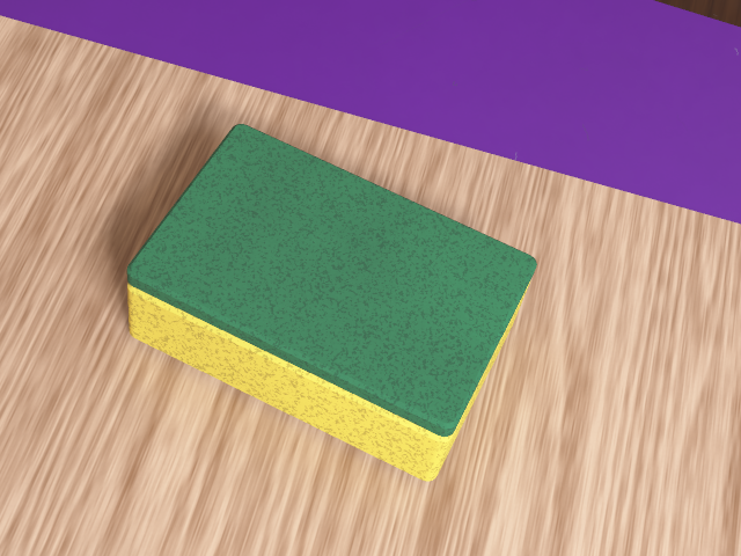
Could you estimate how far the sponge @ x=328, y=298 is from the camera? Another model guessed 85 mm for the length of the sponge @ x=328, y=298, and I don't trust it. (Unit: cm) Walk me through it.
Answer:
Physical size ≈ 9.2 cm
Edges: (167, 215), (488, 373)
Apparent size = sqrt((488 - 167)^2 + (373 - 215)^2) = 358 px
Focal length ≈ 1300 px
Distance from the camera = focal length * physical size / apparent size = 1300 * 9.2 / 358 = 33.4 cm
